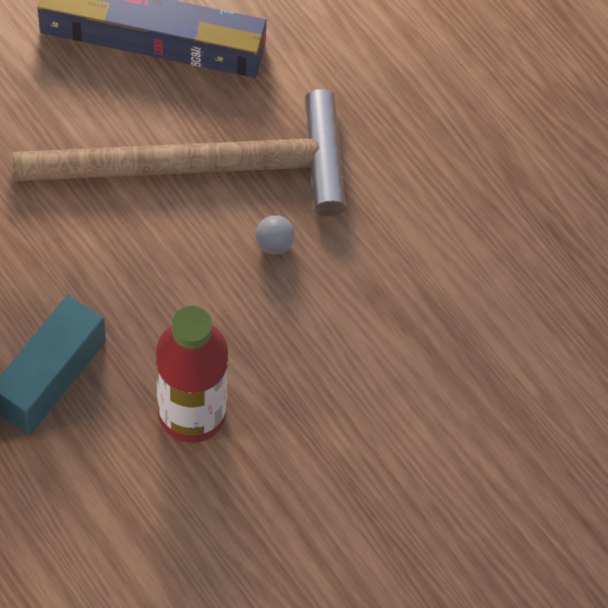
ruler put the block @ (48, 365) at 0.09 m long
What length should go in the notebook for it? 0.09 m
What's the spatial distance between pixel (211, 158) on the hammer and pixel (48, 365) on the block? Approximately 0.2 m
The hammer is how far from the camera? Approximately 1.61 m
